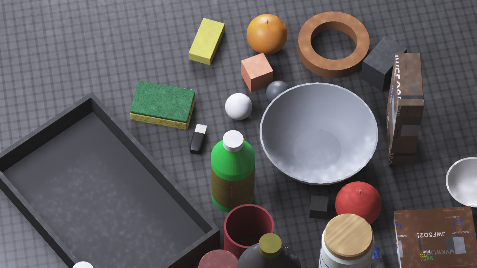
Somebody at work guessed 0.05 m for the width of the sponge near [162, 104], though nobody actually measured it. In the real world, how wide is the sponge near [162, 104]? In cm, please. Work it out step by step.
Depth ≈ 270.6 cm
Edges: (159, 124), (166, 85)
Apparent size = √((166 - 159)² + (124 - 85)²) = 40 px
Focal length ≈ 1710 px
Real size = depth × apparent size / focal length = 270.6 × 40 / 1710 = 6.3 cm
